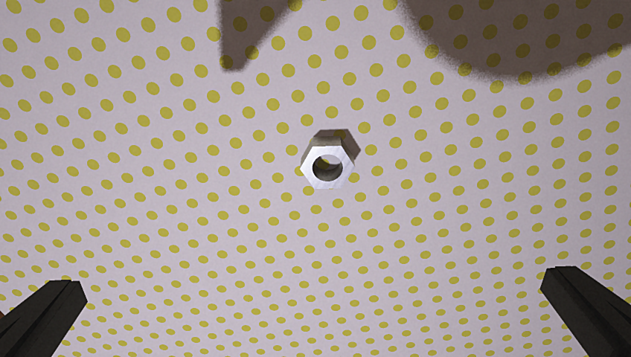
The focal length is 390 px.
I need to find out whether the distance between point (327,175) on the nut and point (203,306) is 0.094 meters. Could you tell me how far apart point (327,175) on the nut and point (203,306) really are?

0.106 meters

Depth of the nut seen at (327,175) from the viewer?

0.163 meters

